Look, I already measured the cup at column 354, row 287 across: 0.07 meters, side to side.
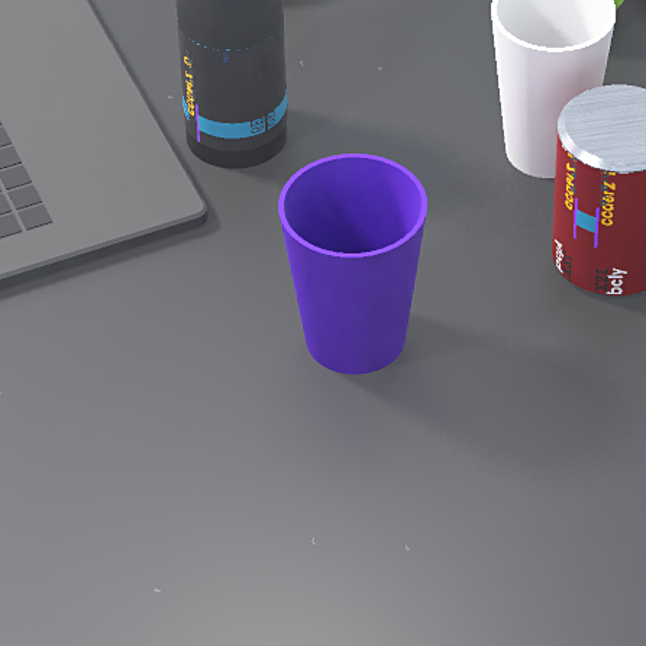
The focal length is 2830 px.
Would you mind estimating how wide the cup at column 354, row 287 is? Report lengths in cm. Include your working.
Physical span = 7.0 cm, as given
There's nothing to calculate: the width is 7.0 cm.
